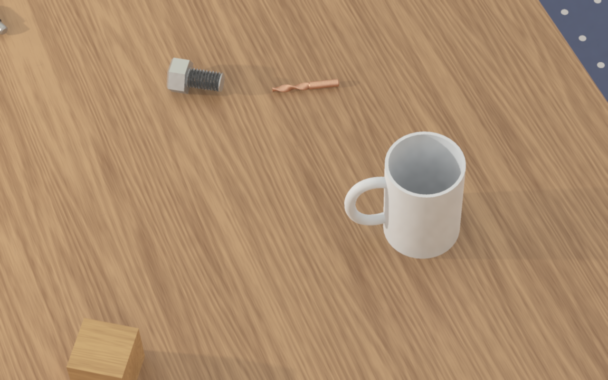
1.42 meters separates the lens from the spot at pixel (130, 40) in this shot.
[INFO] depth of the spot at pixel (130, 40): 1.42 meters
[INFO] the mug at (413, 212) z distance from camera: 1.23 meters
